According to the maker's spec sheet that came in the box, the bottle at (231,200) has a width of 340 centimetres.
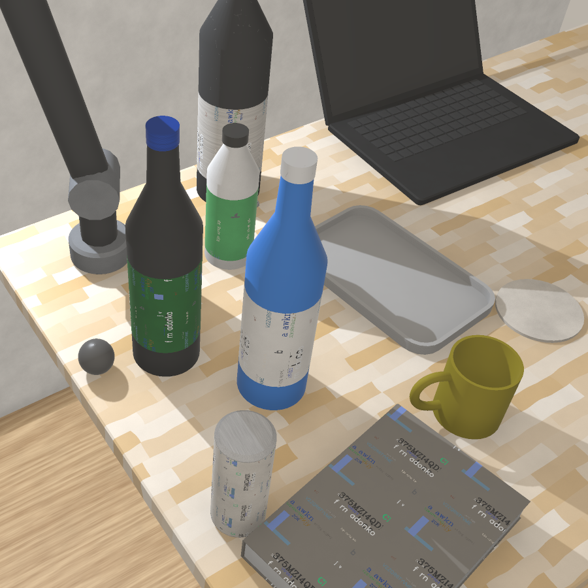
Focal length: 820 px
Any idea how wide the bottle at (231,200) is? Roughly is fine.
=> It looks closer to 6 centimetres, so I'd double-check that 340 centimetres.
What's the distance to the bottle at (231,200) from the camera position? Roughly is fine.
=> 95 centimetres
